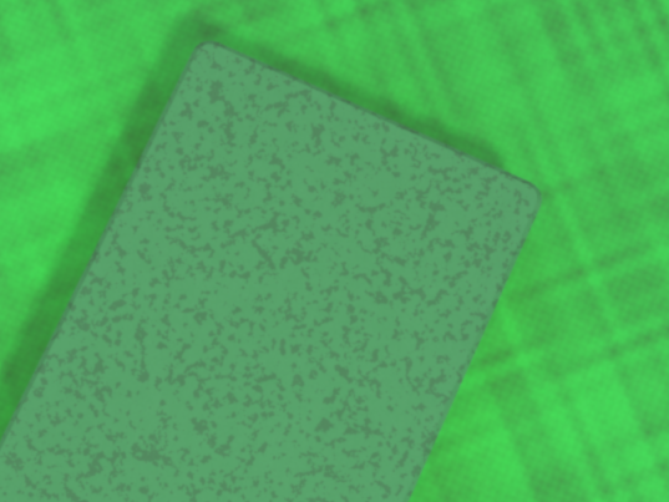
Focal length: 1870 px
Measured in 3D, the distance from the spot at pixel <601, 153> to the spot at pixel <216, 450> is 0.1 m.
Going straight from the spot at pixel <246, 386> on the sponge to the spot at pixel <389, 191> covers 0.04 m.
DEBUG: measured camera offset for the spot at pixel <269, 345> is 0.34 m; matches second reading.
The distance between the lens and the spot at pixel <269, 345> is 0.34 m.
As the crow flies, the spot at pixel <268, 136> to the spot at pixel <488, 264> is 0.05 m.
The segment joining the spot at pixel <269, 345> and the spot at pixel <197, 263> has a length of 0.02 m.
